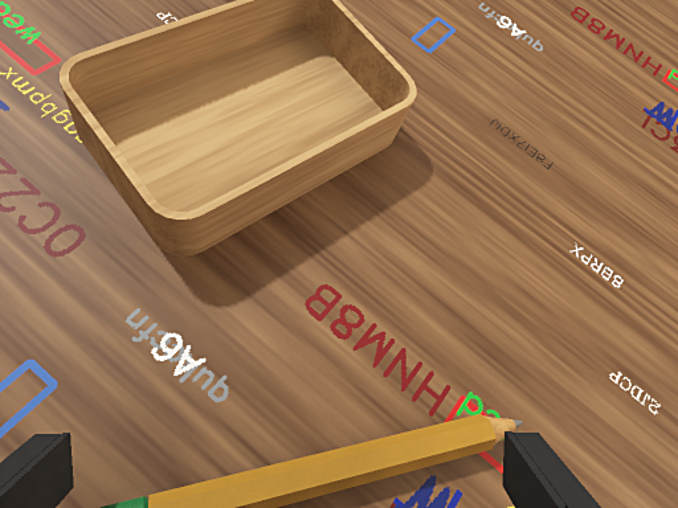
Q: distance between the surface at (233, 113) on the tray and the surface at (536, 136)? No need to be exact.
0.13 m.
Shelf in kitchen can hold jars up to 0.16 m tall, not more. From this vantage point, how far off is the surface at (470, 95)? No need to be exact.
0.22 m.
